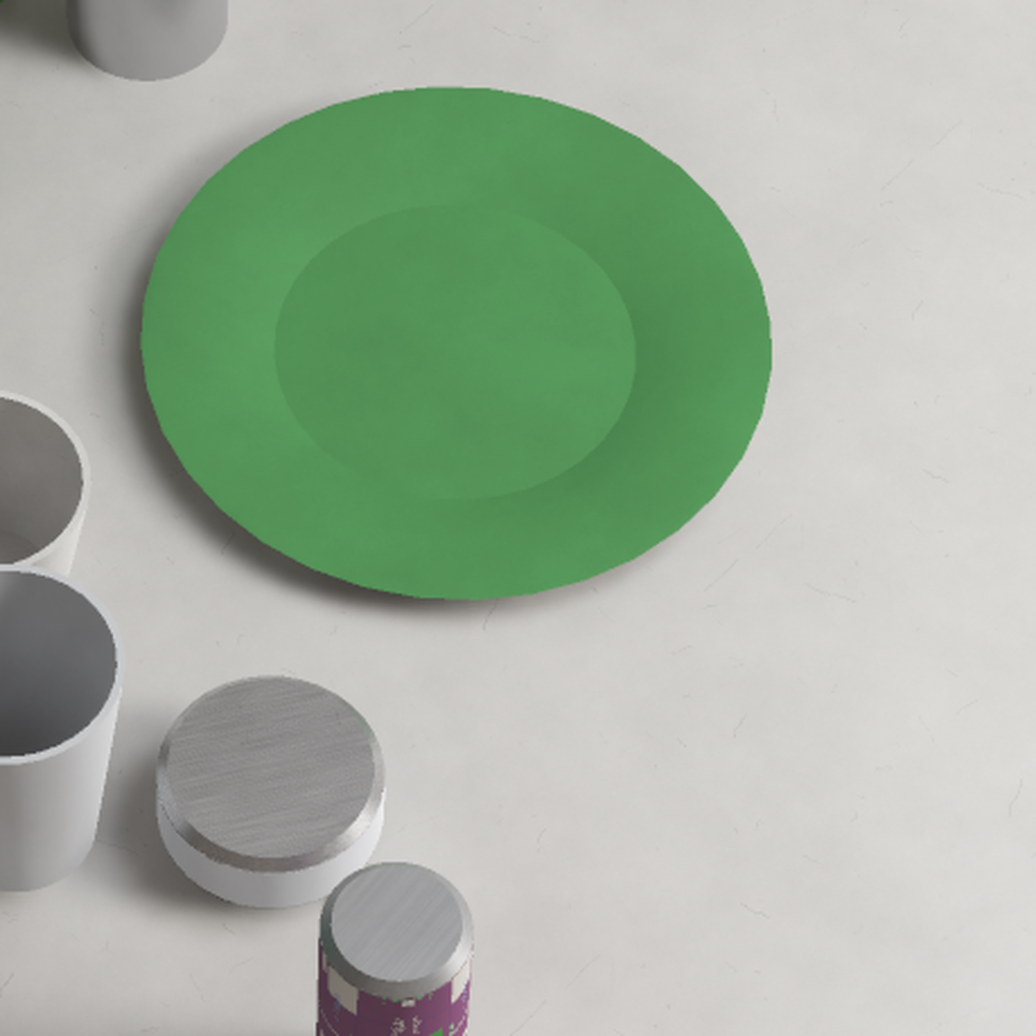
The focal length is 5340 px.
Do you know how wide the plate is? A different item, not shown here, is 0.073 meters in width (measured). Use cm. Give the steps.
Depth ≈ 211.9 cm
Edges: (143, 327), (770, 358)
Apparent size = √((770 − 143)² + (358 − 327)²) = 628 px
Real size = depth × apparent size ÷ focal length = 211.9 × 628 ÷ 5340 = 24.9 cm
